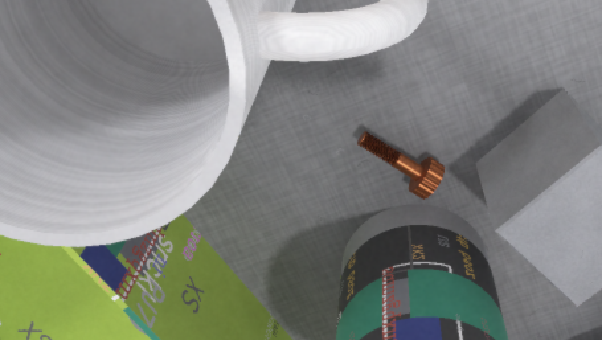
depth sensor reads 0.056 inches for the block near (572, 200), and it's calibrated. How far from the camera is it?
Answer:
It looks closer to 8.5 inches, so I'd double-check that 0.056 inches.
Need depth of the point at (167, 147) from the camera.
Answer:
7.5 inches, roughly.
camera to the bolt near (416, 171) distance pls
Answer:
Its depth is about 10.2 inches.
